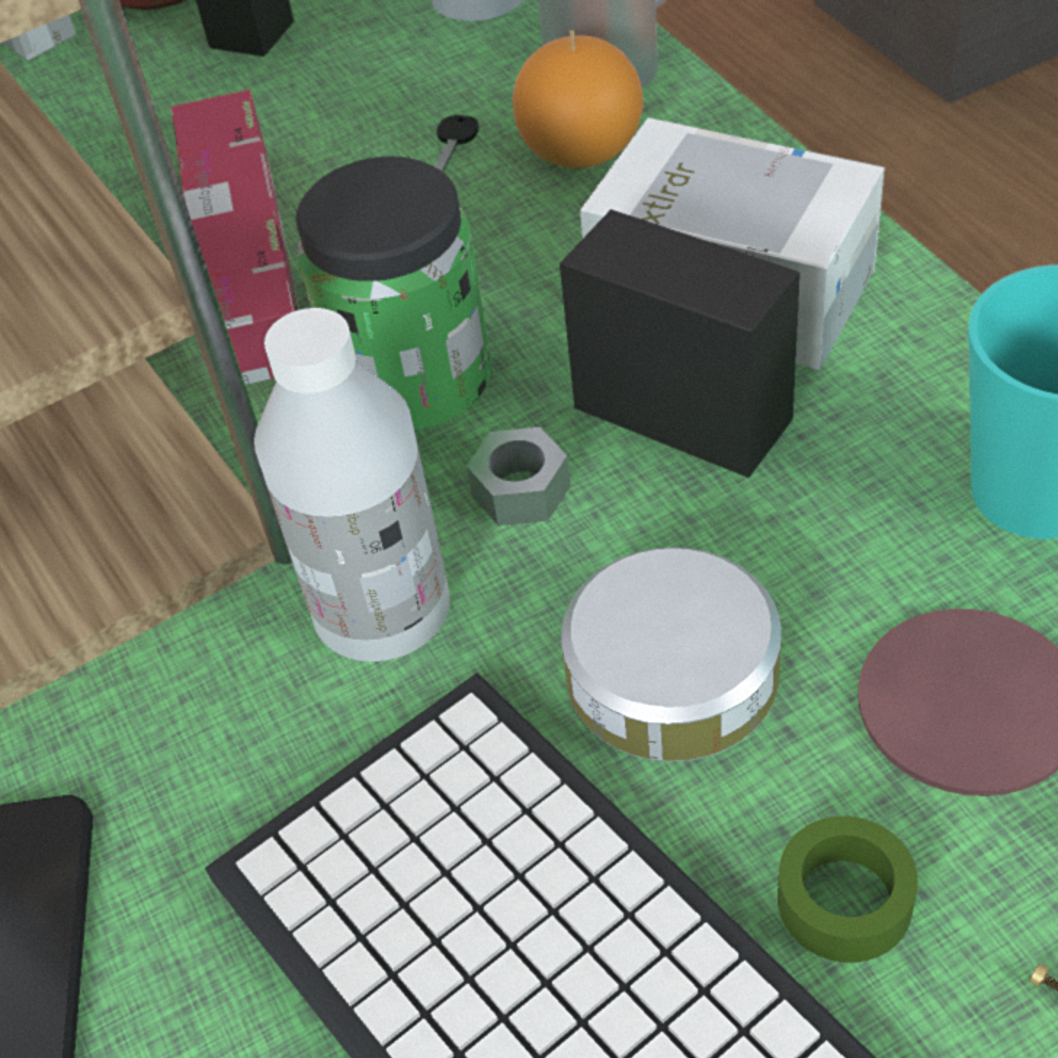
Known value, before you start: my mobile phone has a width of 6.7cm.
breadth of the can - 8.2cm
